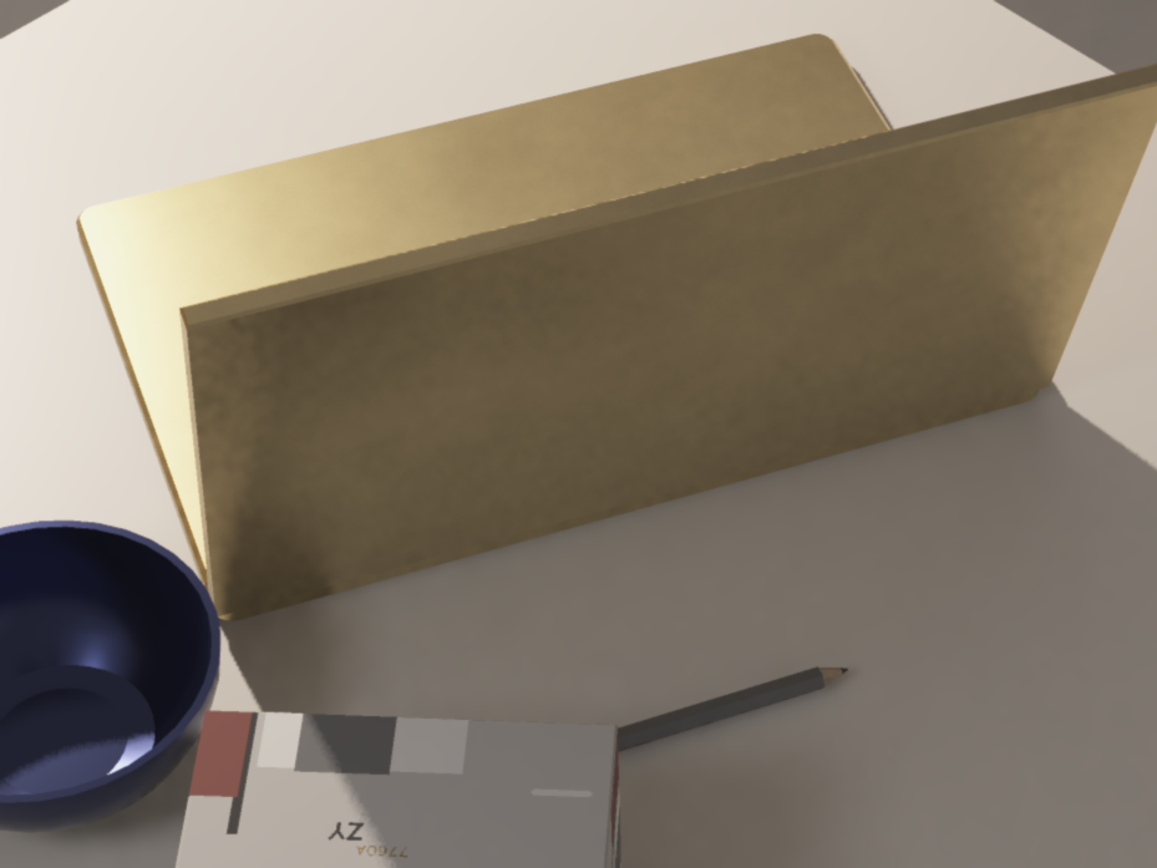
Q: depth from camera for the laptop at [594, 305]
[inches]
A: 37.6
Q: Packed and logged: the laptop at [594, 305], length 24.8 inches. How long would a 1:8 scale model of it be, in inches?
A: 3.1
